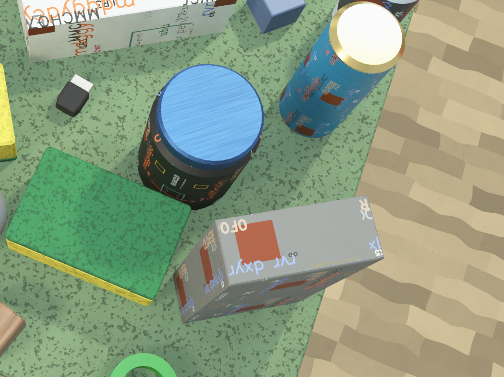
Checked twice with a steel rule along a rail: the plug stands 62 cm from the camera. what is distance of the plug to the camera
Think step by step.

Distance ≈ 62.0 cm (given)
So the depth is 62.0 cm.
